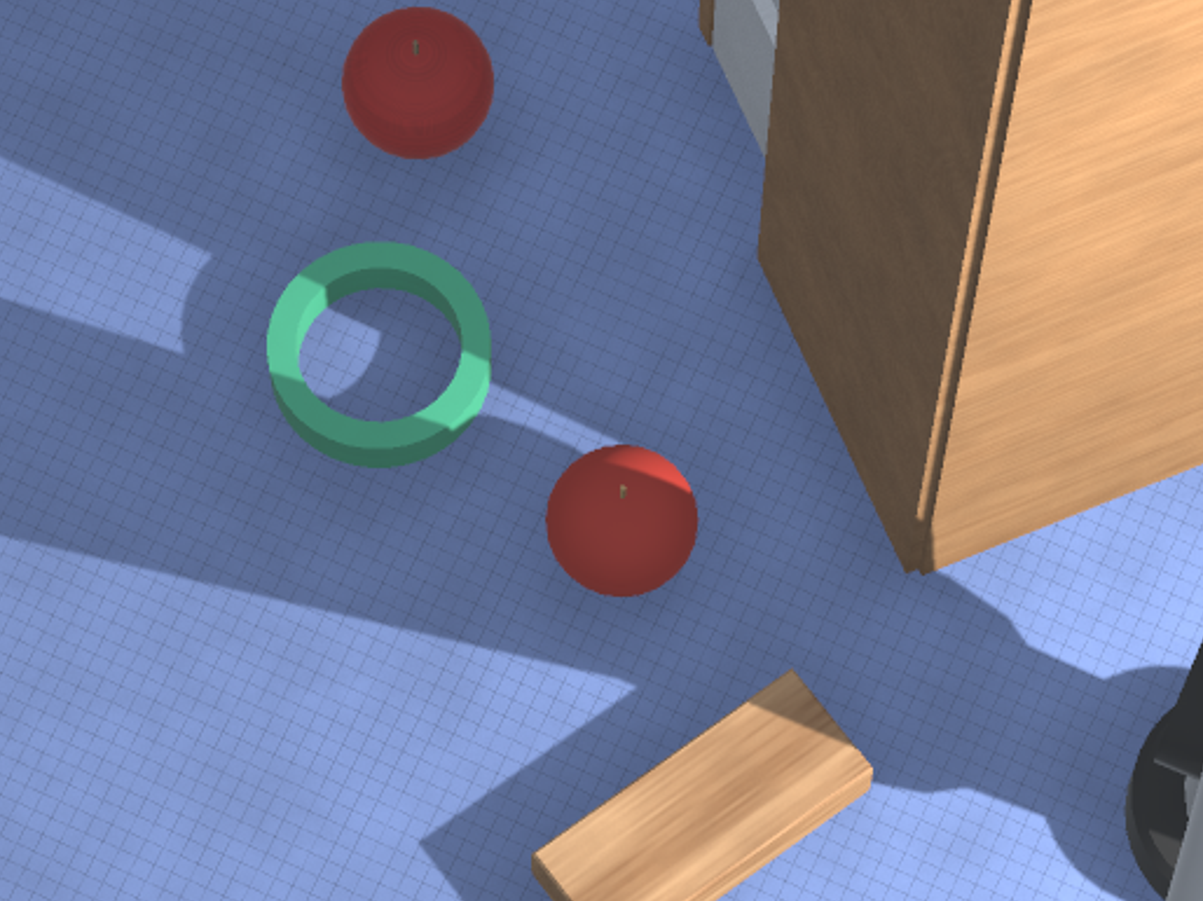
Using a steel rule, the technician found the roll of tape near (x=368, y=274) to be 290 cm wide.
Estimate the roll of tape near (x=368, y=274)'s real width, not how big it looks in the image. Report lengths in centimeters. About 10 cm, going by the photo. Is 290 cm a typo?
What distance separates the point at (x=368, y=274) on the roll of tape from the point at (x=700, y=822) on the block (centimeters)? About 31 cm
